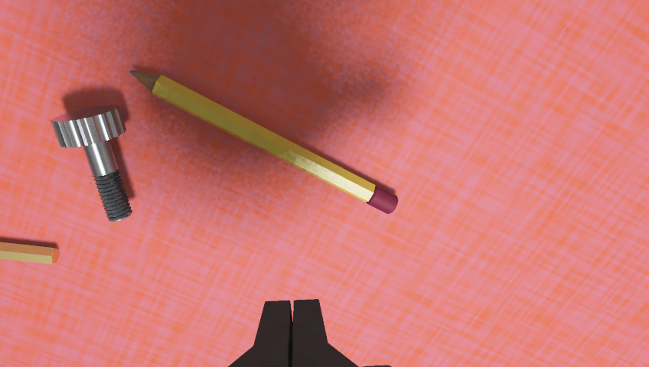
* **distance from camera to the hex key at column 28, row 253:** 25 centimeters.
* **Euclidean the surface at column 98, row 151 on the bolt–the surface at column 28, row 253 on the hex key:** 8 centimeters.
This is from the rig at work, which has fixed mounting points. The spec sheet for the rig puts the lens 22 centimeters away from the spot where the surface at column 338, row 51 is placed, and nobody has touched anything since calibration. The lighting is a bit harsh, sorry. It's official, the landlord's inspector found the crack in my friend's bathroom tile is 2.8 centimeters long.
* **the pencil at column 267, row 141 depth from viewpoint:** 23 centimeters.
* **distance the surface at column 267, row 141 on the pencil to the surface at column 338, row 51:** 5 centimeters.
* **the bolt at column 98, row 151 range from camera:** 22 centimeters.
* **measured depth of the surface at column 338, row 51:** 22 centimeters.
